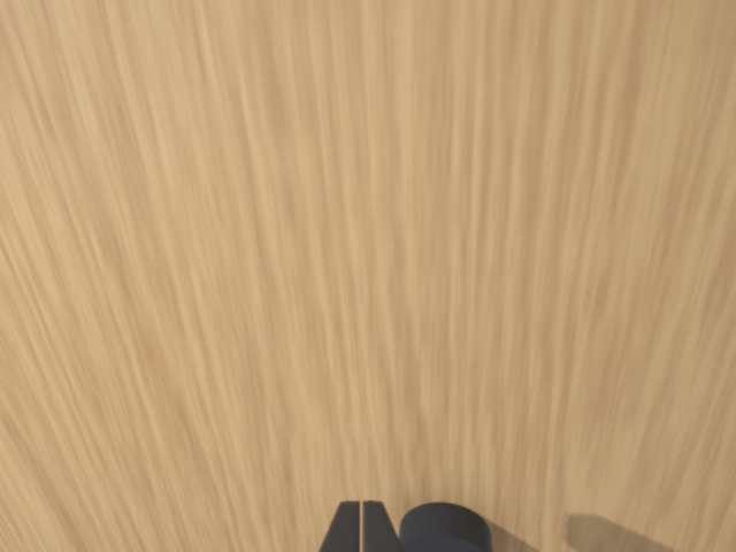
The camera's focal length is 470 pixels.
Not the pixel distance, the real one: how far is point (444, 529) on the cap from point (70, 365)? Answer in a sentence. In the real scene, point (444, 529) on the cap and point (70, 365) are separated by 12.2 cm, point to point.
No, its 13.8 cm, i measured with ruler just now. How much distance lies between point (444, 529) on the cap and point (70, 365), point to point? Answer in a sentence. The vector from point (444, 529) on the cap to point (70, 365) has a length of 13.8 cm.
